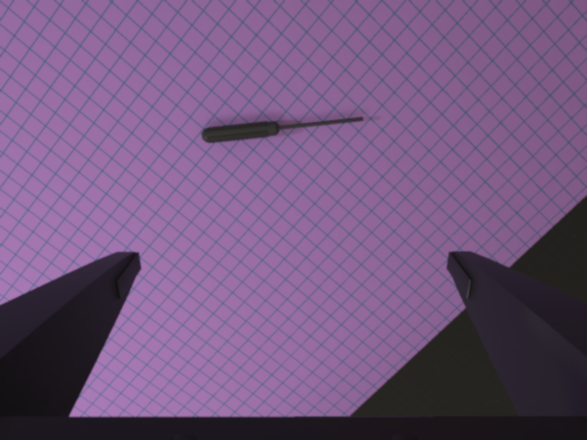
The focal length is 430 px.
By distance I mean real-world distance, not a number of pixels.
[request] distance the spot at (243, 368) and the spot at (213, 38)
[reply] 32 centimetres
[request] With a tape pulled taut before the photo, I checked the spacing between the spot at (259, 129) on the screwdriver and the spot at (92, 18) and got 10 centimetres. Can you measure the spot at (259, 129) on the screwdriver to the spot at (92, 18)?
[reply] 10 centimetres
